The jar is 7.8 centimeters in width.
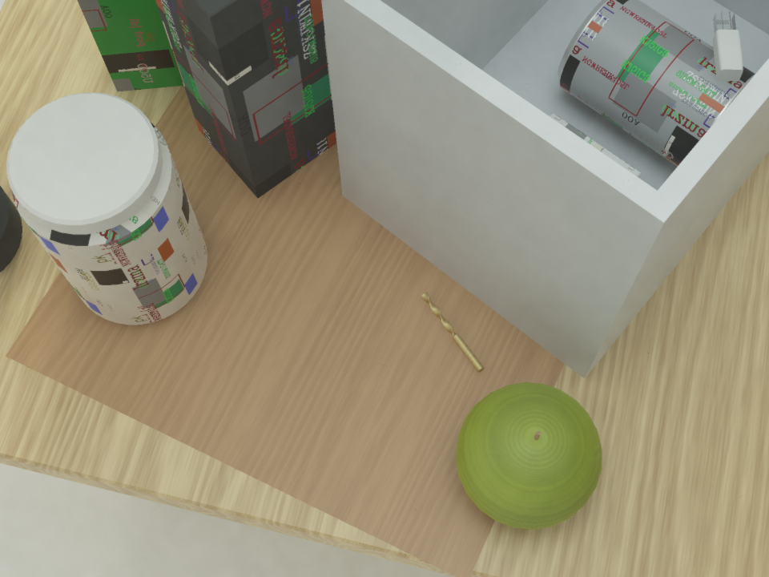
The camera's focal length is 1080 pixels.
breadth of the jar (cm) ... 7.8
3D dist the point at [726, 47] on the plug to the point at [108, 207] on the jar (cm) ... 34.6
